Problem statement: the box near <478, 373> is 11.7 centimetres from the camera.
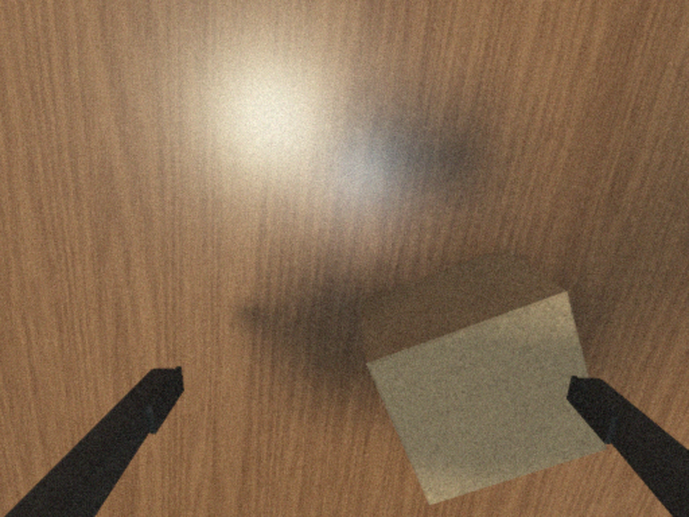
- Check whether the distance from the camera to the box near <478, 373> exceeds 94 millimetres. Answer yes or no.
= yes
